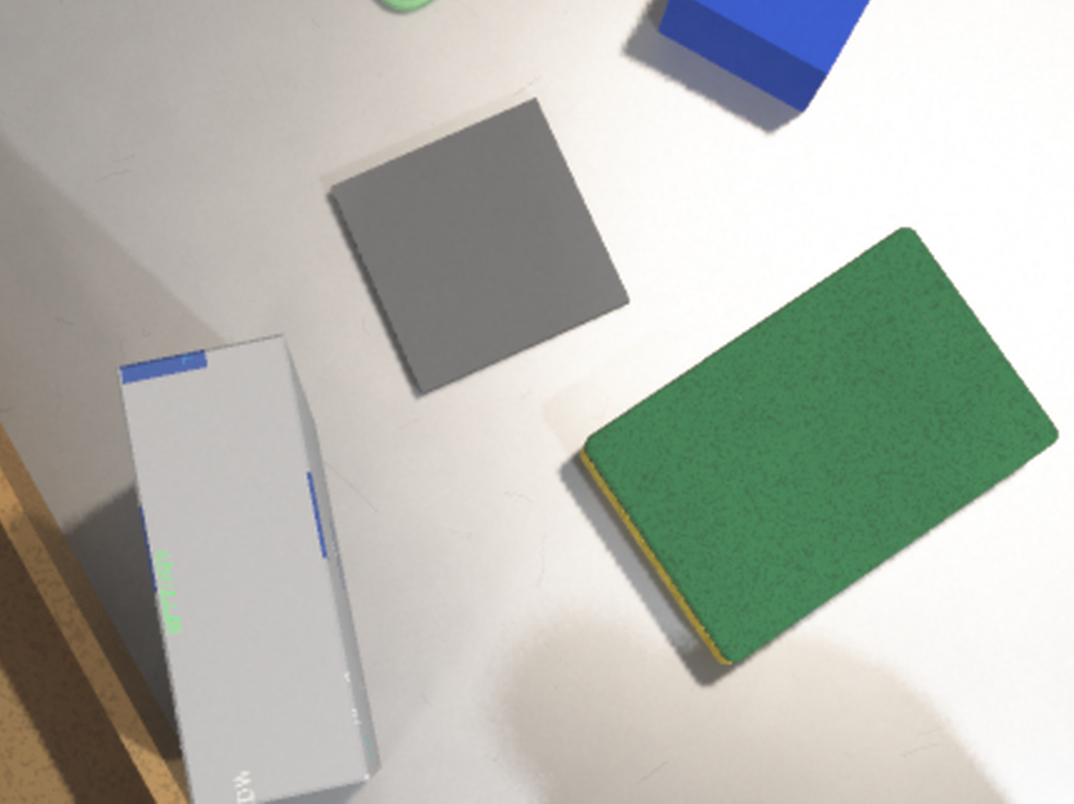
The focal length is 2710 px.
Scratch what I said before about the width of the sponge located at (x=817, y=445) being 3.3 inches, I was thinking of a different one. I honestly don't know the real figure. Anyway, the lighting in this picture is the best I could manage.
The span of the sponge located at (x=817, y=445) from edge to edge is 2.9 inches.
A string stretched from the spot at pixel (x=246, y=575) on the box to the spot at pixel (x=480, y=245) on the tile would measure 8.4 inches.
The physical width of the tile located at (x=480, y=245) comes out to 2.6 inches.
